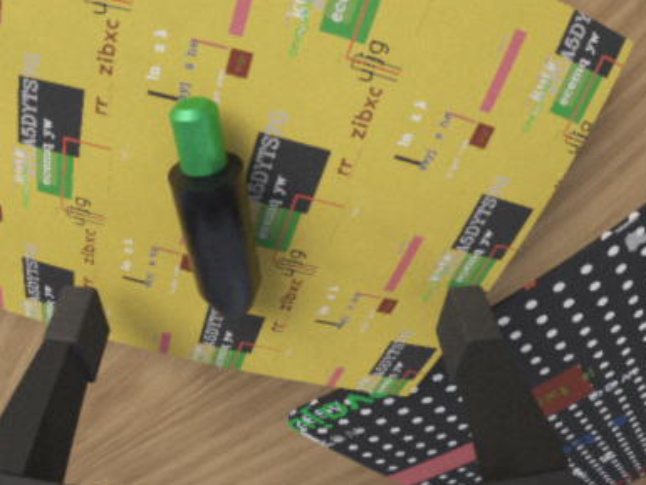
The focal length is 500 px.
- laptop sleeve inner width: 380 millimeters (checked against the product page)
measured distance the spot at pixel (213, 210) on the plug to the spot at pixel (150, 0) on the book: 41 millimeters
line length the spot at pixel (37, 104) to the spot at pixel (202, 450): 169 millimeters
